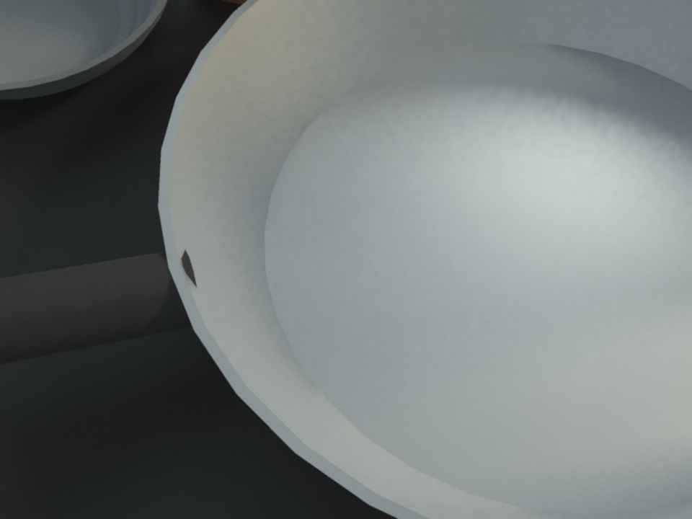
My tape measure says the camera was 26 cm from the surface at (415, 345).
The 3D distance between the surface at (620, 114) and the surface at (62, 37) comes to 22 cm.
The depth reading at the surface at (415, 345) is 26 cm.
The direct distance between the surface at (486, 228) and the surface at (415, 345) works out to 5 cm.
